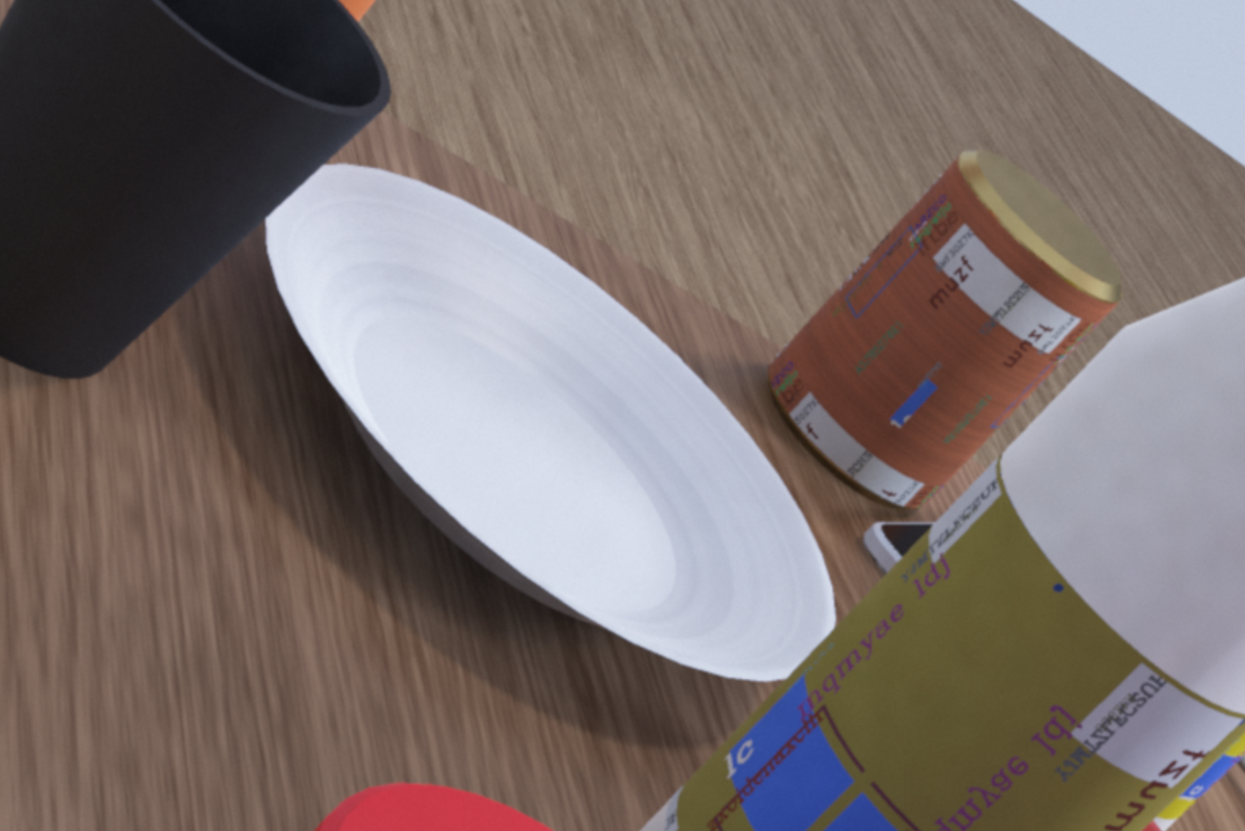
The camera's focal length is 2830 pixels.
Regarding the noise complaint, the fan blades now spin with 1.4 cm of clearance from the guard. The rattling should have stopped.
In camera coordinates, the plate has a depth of 83 cm.
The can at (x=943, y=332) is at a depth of 95 cm.
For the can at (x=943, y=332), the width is 7 cm.
